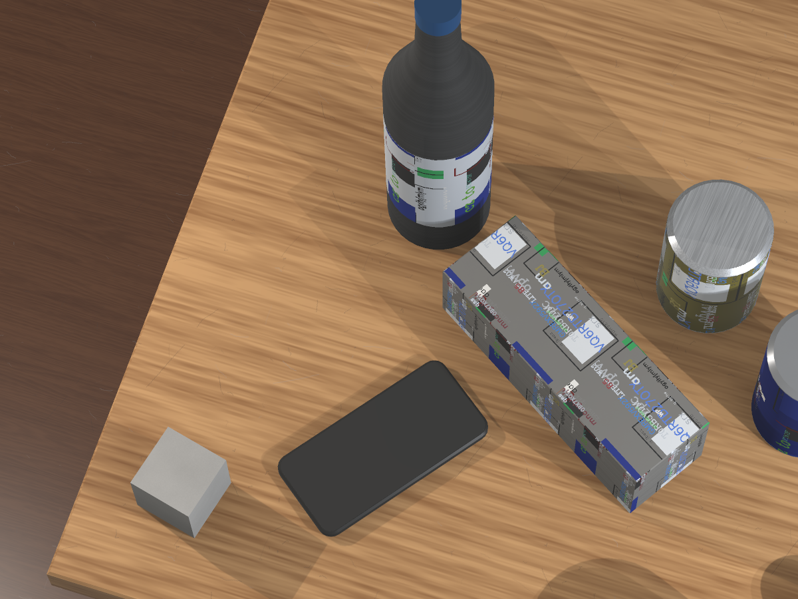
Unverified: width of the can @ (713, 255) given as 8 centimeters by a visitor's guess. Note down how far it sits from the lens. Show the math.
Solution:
Physical size ≈ 7.2 cm
Endpoints: (663, 242), (764, 270)
Apparent size = √((764 − 663)² + (270 − 242)²) = 105 px
Focal length ≈ 2720 px
Depth = focal length × physical size ÷ apparent size = 2720 × 7.2 ÷ 105 = 186.5 cm
